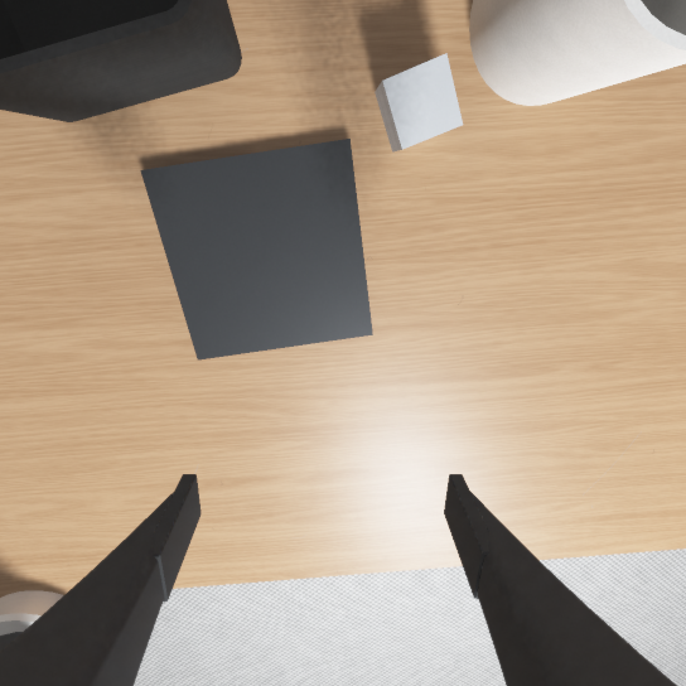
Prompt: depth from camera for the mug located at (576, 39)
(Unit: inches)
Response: around 4.9 inches

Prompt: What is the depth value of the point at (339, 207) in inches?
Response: around 8.1 inches

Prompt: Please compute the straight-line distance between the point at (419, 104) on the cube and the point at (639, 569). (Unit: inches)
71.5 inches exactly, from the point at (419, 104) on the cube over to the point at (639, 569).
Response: 71.5 inches

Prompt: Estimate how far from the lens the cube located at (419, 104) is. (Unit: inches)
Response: around 6.7 inches

